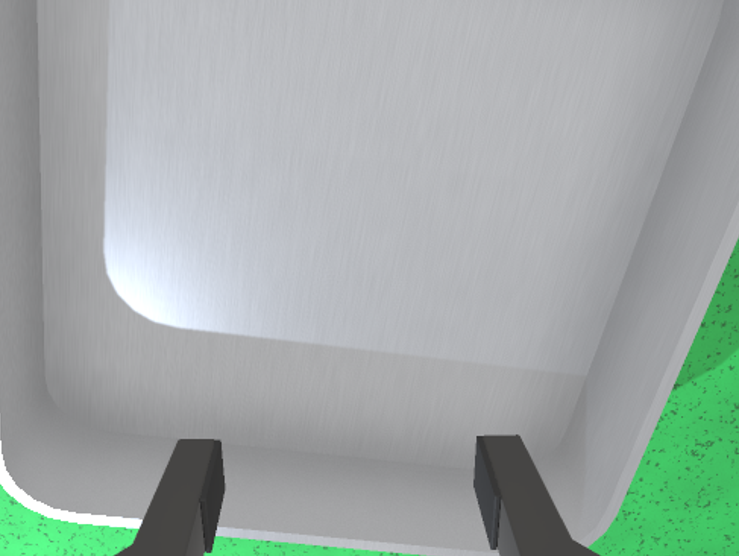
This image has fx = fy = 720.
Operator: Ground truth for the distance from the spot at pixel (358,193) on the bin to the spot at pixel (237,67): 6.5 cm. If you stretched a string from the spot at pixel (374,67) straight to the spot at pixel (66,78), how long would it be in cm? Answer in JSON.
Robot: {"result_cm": 11}
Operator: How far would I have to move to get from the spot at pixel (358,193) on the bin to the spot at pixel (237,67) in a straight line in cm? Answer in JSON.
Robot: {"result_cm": 6.5}
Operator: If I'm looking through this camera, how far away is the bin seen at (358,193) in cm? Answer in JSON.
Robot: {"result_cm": 27.9}
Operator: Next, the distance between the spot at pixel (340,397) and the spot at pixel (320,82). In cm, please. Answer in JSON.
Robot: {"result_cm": 13.8}
